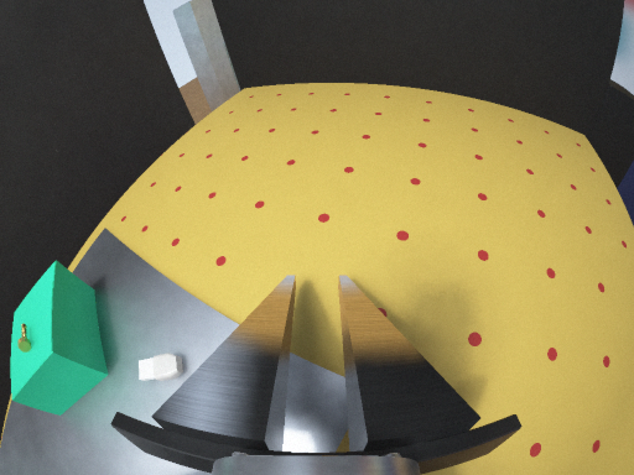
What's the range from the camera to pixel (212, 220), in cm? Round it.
around 21 centimetres
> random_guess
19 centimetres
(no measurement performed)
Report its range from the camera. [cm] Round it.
around 21 centimetres
